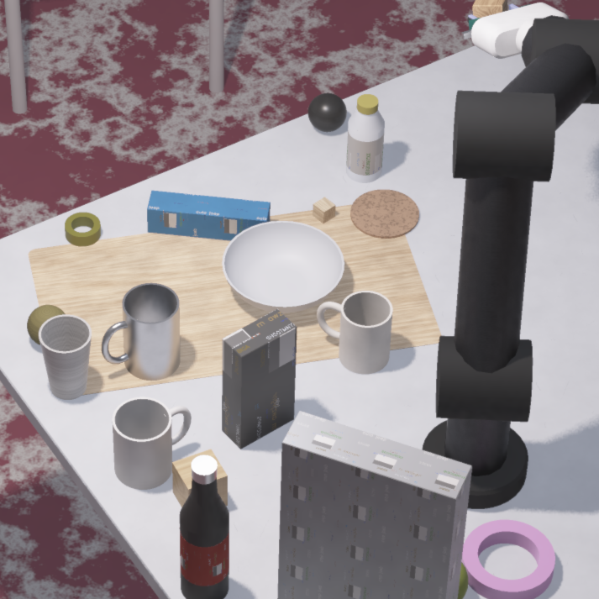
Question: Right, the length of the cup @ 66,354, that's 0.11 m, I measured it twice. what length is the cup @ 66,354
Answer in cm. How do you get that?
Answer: True size: about 11.0 cm, as given
So the length is 11.0 cm.
